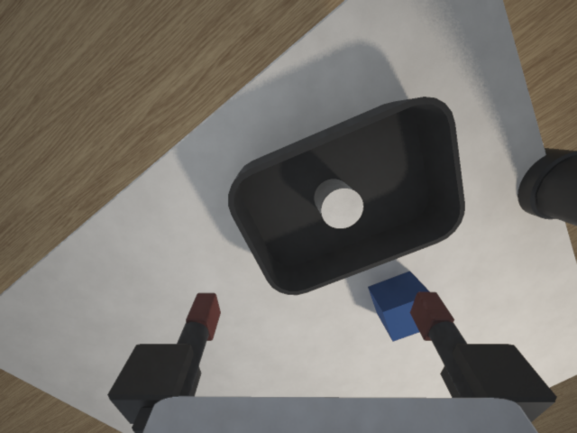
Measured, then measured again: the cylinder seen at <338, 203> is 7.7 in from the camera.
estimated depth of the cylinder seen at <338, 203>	7.7 in
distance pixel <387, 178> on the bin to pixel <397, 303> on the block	4.9 in
